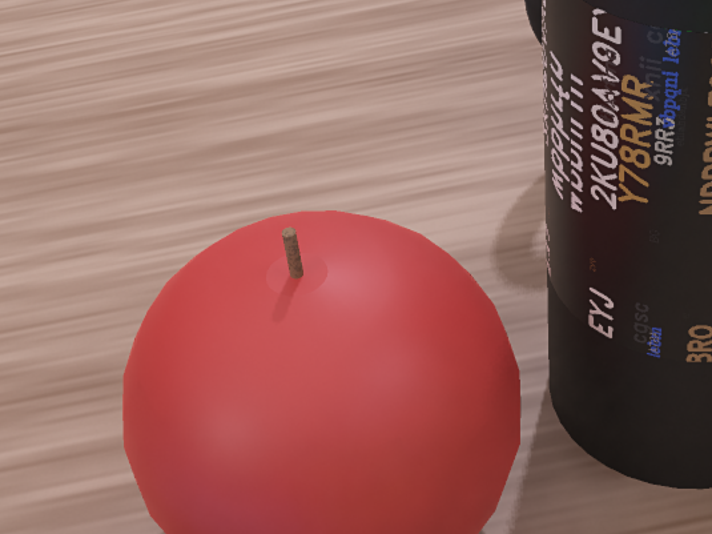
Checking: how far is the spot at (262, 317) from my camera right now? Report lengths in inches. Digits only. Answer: 9.3
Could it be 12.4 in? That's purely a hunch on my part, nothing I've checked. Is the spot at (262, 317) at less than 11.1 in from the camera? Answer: yes
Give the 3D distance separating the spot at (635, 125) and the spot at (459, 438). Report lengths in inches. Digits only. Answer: 2.4
